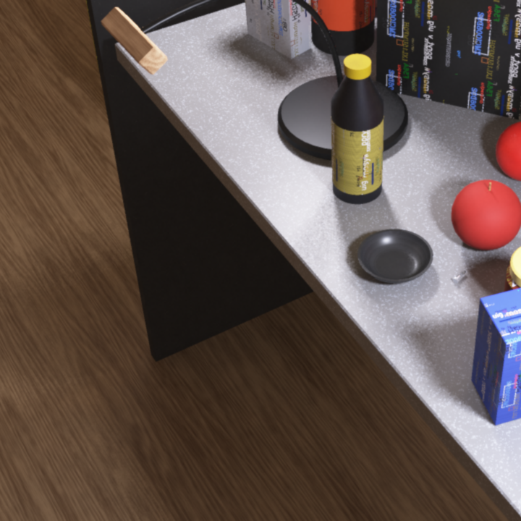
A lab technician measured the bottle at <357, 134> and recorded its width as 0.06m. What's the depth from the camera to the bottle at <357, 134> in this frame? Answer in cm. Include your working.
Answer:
True span ≈ 6.0 cm (given)
Edges: (331, 129), (383, 129)
Span in the image = 383 - 331 = 52 px
Focal length ≈ 1180 px
Depth = focal length × true span / span in the image = 1180 × 6.0 / 52 = 136.2 cm
